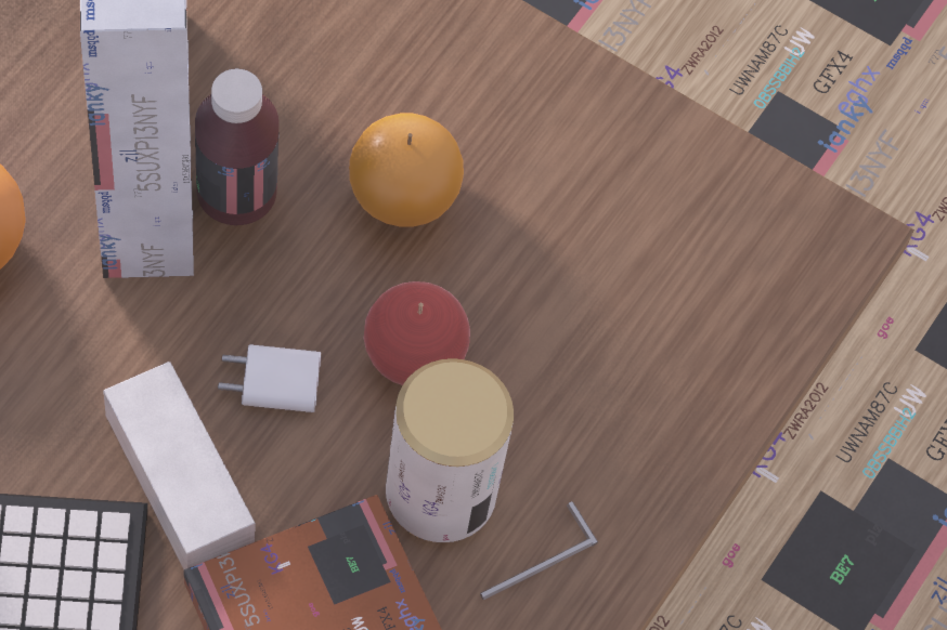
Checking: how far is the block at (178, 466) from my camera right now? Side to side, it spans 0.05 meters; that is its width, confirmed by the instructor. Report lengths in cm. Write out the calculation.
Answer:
Real size ≈ 5.0 cm (as stated)
Endpoints: (140, 485), (215, 447)
Size in pixels = √((215 − 140)² + (485 − 447)²) = 84 px
Focal length ≈ 2680 px
Distance = focal length × real size / size in pixels = 2680 × 5.0 / 84 = 159.5 cm
